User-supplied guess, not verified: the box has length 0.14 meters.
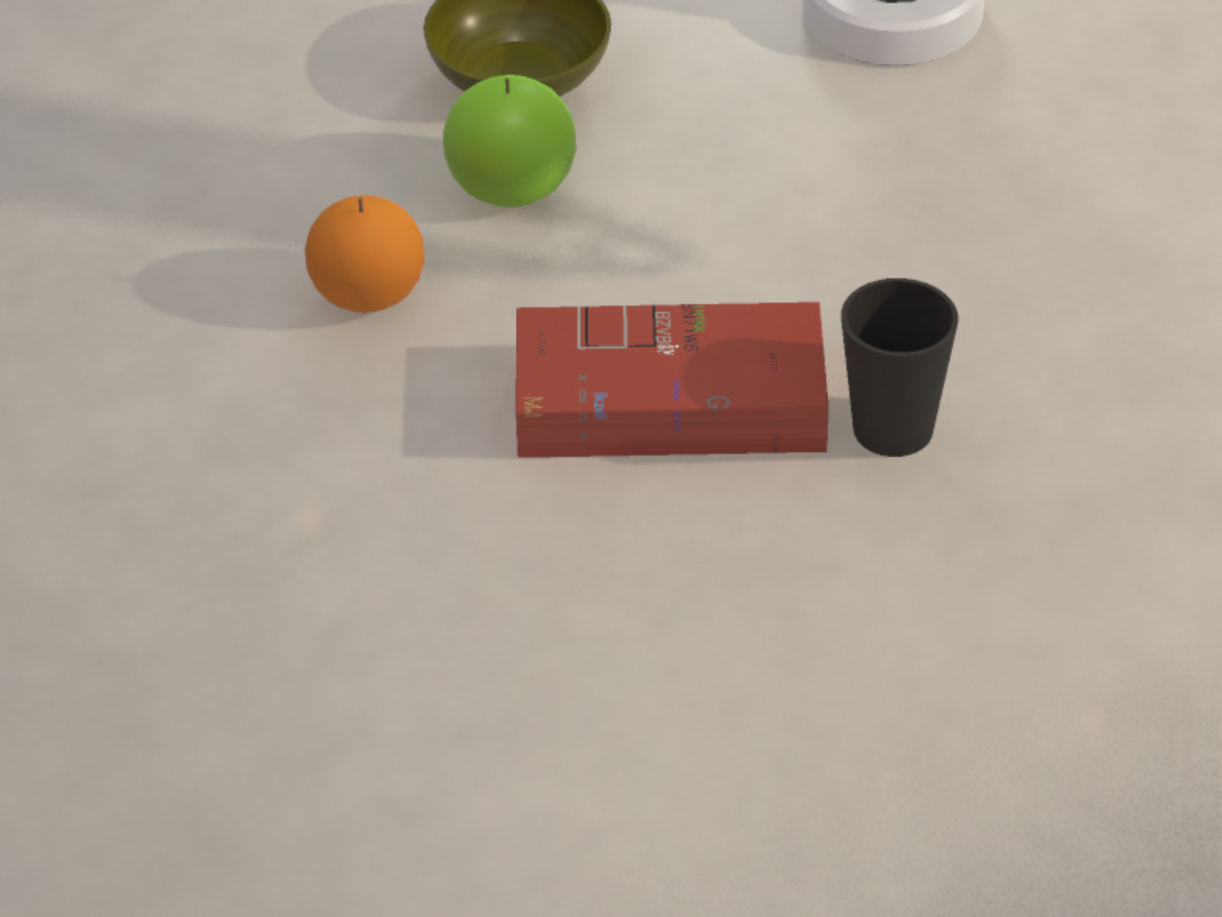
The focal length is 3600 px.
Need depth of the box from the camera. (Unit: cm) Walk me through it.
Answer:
True span ~ 17.7 cm
Opposite edges: (517, 382), (825, 376)
Span in pixels = sqrt((825 - 517)**2 + (382 - 376)**2) = 308 px
Depth = focal length * true span / span in pixels = 3600 * 17.7 / 308 = 206.9 cm
